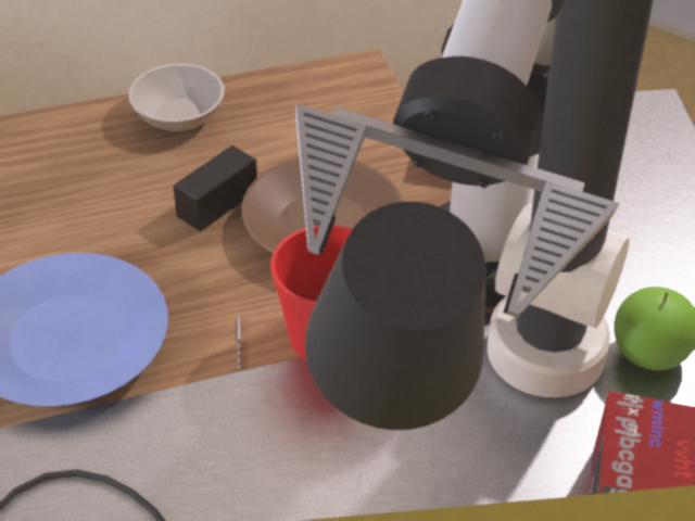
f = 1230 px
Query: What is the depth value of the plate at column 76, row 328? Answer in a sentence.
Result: It's about 100.4 centimeters away.
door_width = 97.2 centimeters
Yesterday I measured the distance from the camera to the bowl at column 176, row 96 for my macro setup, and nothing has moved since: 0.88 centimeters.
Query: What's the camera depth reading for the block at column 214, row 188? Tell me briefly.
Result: Close to 107.6 centimeters.
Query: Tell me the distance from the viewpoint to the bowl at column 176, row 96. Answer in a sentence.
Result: 0.88 centimeters can't be right. It looks like about 122.3 centimeters.
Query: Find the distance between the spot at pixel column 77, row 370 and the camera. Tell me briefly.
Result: Around 97.2 centimeters.
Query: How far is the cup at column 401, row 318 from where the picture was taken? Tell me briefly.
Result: About 50.5 centimeters from the camera.
